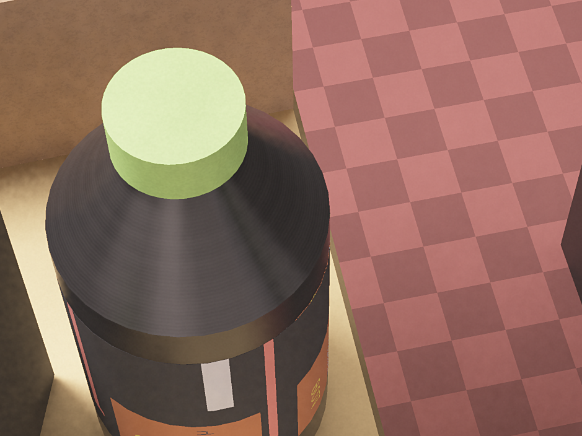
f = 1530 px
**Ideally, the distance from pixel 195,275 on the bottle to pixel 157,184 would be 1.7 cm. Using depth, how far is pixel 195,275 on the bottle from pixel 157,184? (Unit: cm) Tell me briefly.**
They're about 2.5 cm apart.

